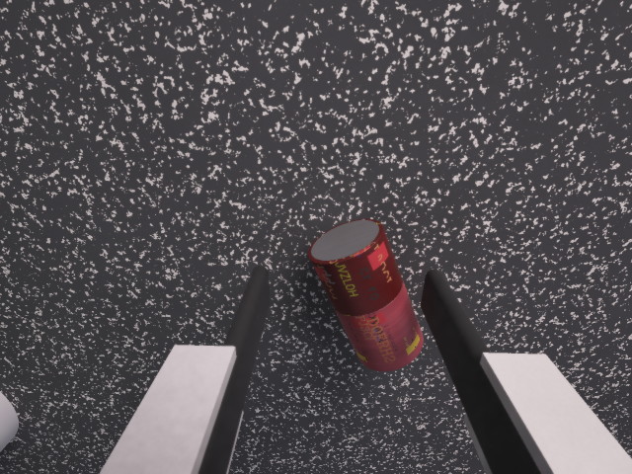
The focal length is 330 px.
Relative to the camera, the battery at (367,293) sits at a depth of 0.128 meters.
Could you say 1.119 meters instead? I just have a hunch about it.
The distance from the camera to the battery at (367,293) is 0.128 meters.
